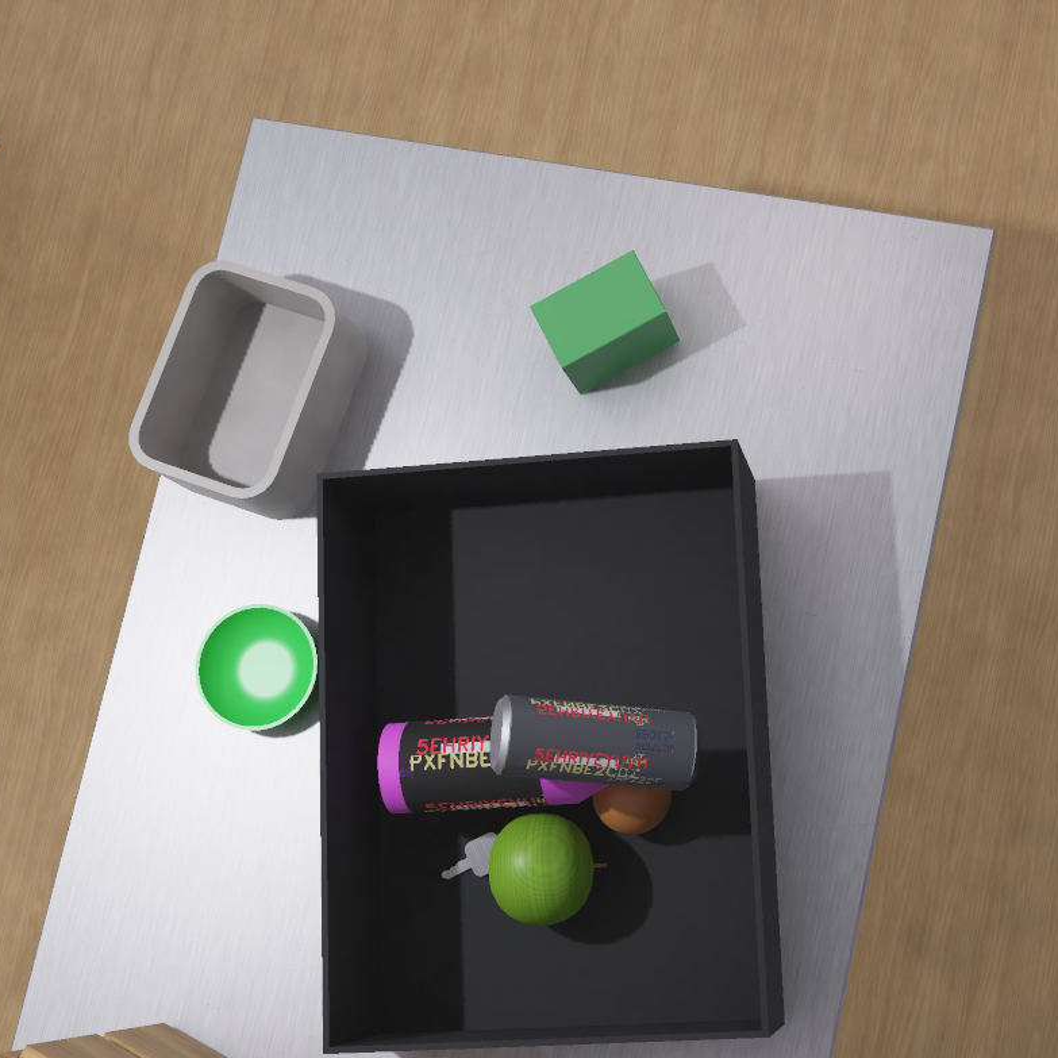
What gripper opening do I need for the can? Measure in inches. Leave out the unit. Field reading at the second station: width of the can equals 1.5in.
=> 1.5
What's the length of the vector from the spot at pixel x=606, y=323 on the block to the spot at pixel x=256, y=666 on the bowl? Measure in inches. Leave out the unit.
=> 11
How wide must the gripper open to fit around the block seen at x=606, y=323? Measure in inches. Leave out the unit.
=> 2.5
